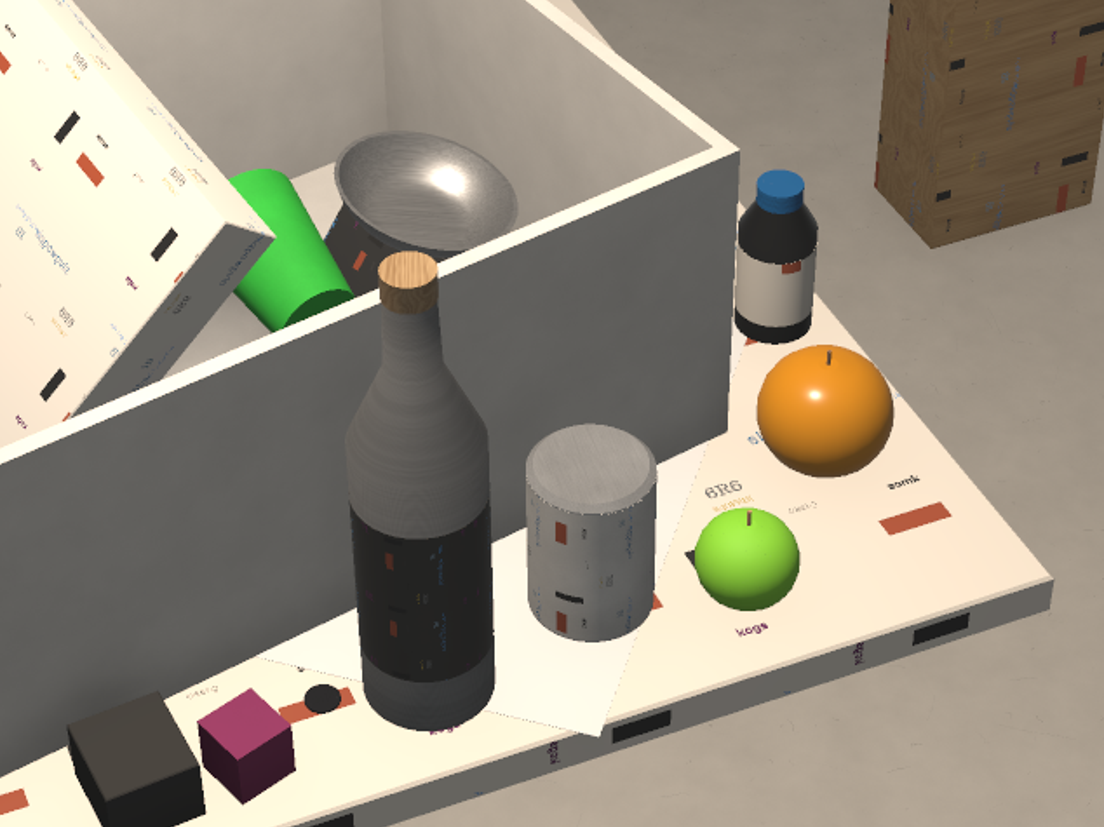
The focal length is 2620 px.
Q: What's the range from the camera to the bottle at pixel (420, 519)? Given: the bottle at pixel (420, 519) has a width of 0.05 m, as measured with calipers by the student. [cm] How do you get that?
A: Actual size = 5.0 cm, as given
Endpoints: (348, 493), (488, 488)
Size in pixels = √((488 - 348)² + (493 - 488)²) = 140 px
Distance from the camera = focal length · actual size / size in pixels = 2620 · 5.0 / 140 = 93.6 cm
